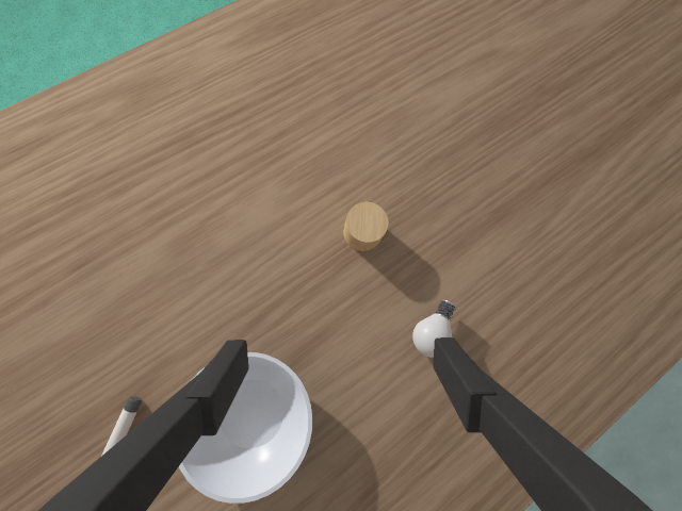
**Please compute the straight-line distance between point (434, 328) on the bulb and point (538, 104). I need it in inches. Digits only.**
10.8

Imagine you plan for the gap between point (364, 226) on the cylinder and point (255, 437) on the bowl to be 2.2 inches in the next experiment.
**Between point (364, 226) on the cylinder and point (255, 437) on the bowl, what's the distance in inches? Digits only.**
7.4

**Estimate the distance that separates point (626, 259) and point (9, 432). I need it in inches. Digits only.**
21.6

